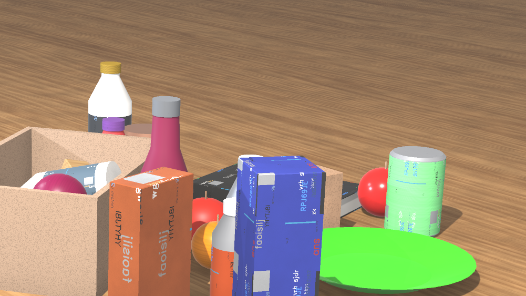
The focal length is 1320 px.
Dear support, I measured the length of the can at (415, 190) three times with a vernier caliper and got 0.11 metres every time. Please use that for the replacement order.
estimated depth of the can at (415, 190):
1.65 metres
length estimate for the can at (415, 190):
0.11 metres
